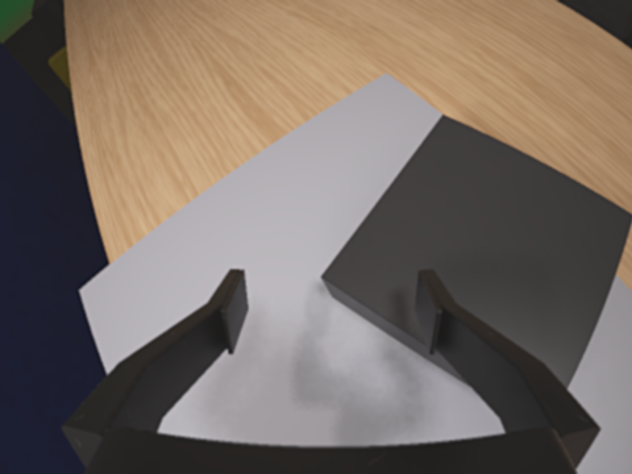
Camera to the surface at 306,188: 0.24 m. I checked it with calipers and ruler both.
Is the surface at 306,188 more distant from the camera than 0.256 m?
no
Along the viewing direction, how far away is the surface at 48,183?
around 0.677 m
